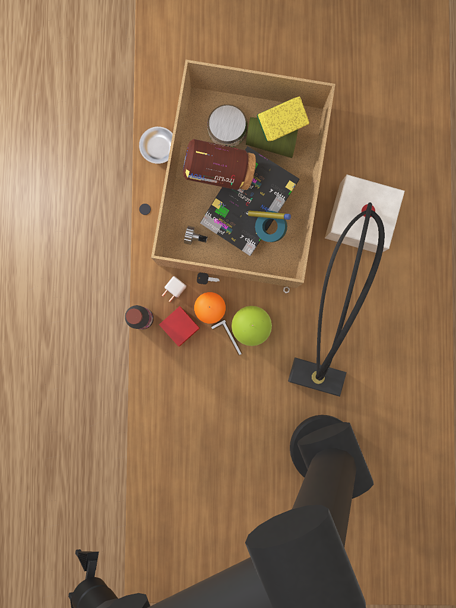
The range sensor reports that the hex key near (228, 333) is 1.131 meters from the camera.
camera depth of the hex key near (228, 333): 1.131 meters
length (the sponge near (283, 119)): 0.082 meters
